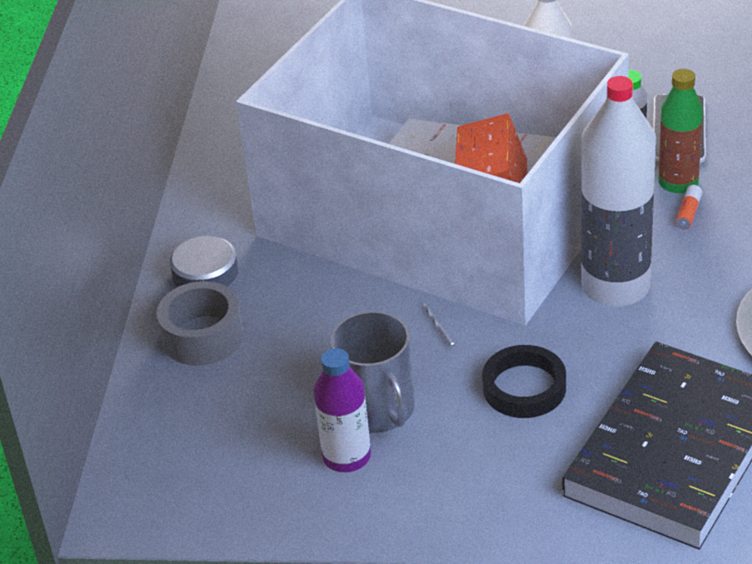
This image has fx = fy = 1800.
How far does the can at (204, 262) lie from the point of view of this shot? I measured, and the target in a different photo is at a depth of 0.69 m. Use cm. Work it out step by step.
Physical span ≈ 8.6 cm
Edges: (170, 261), (236, 261)
Span in pixels = 236 − 170 = 66 px
Depth = focal length × physical span ÷ span in pixels = 1800 × 8.6 ÷ 66 = 234.5 cm
